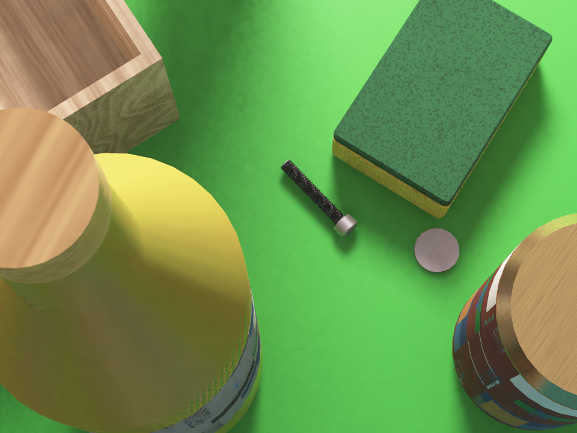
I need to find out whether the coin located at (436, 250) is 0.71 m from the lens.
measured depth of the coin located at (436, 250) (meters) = 0.527
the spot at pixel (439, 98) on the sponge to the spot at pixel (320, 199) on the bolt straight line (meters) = 0.066
